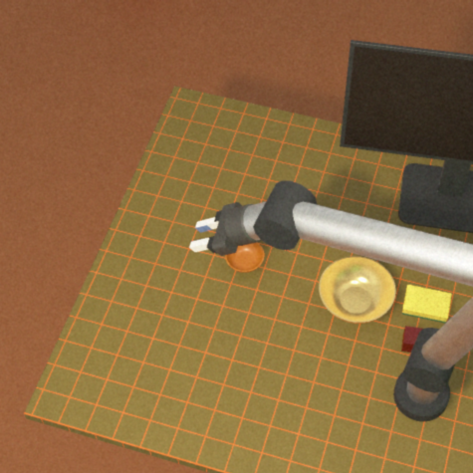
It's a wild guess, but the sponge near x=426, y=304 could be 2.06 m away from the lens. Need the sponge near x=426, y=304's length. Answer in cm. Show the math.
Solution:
Depth ≈ 209.2 cm
Edge pixels: (404, 299), (448, 308)
Size in the image = √((448 - 404)² + (308 - 299)²) = 45 px
Focal length ≈ 990 px
Physical size = depth × size in the image / focal length = 209.2 × 45 / 990 = 9.5 cm
